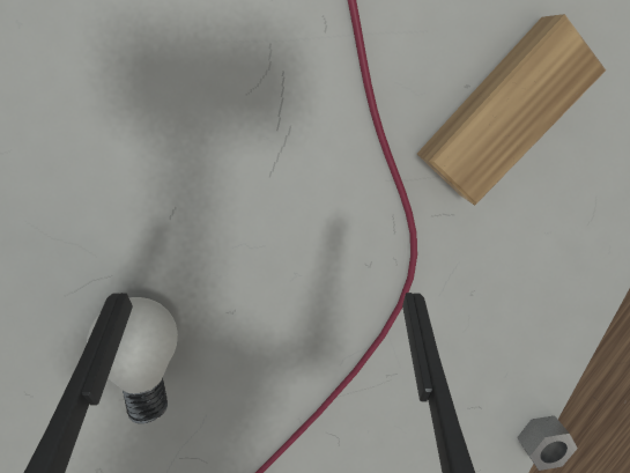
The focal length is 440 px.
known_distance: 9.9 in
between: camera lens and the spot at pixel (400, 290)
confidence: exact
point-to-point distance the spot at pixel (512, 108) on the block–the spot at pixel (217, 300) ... 6.9 in.
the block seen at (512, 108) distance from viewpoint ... 7.8 in.
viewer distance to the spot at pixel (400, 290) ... 9.9 in.
